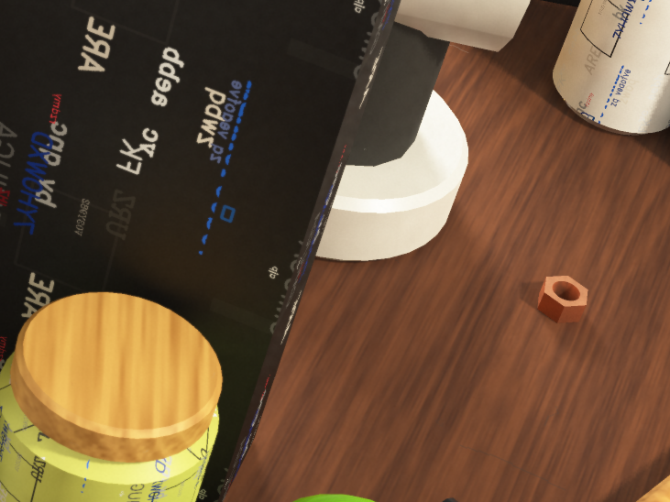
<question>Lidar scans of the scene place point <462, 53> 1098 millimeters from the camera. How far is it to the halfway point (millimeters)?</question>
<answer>549 millimeters</answer>
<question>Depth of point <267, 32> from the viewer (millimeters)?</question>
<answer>About 675 millimeters</answer>
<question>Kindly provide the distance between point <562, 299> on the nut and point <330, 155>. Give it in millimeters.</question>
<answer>About 279 millimeters</answer>
